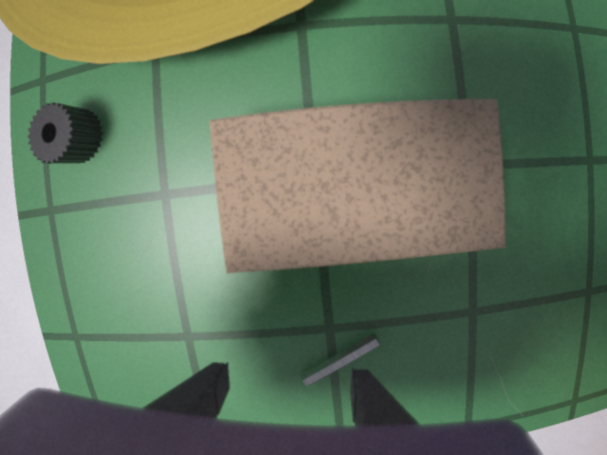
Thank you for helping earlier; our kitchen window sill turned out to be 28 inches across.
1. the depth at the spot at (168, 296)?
Around 5.7 inches
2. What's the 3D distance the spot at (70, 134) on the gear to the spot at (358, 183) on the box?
Around 3.8 inches
